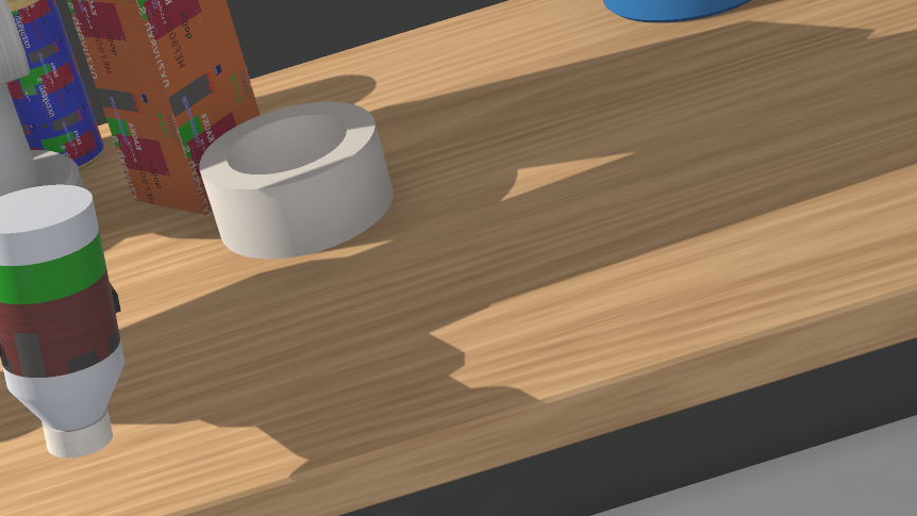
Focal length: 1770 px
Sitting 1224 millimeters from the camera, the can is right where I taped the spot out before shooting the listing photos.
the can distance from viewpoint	1224 millimeters
